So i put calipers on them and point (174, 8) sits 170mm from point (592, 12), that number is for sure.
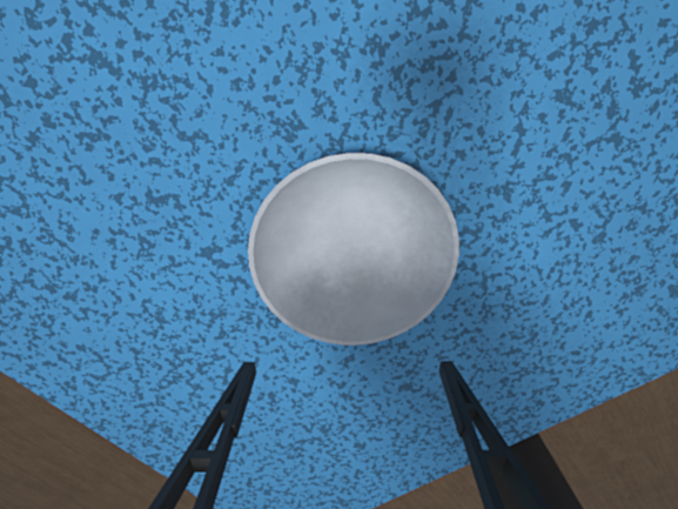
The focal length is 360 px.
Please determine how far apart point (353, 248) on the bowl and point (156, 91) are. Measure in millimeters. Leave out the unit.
113
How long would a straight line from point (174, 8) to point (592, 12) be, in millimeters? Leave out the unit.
170
